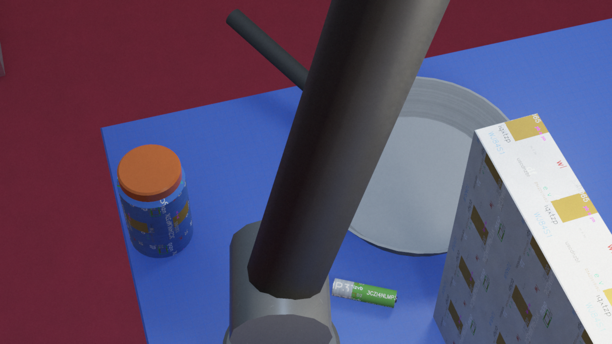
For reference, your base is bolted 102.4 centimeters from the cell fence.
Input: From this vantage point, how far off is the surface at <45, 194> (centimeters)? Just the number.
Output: 199.8
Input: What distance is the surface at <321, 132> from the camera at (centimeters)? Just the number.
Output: 66.9
